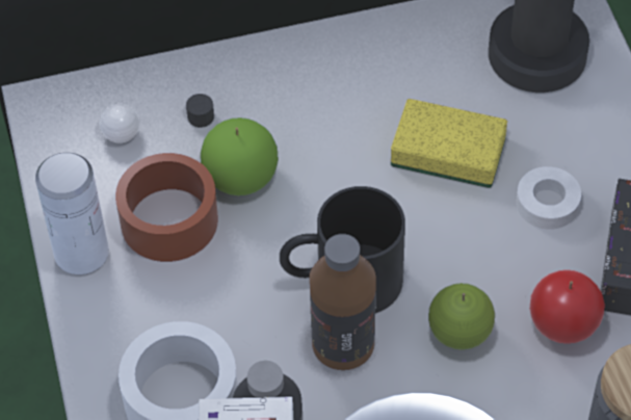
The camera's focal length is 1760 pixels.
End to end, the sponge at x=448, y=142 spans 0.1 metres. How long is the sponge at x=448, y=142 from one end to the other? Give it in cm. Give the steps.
True span ≈ 10.0 cm, as given
No estimate is needed, so the answer is 10.0 cm.
